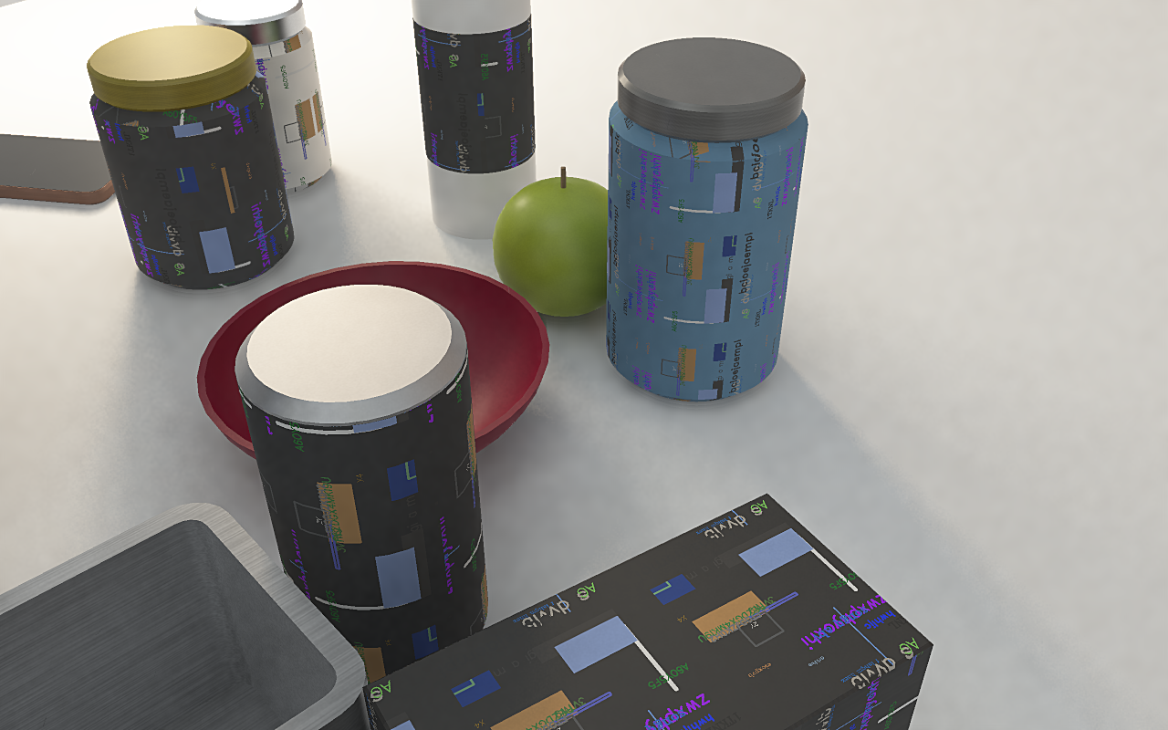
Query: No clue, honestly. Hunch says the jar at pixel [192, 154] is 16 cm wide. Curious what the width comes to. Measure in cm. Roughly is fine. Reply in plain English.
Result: The jar at pixel [192, 154] measures 8 cm across.
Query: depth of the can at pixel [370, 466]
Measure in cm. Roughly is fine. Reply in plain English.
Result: The camera sees the can at pixel [370, 466] at a depth of 30 cm.
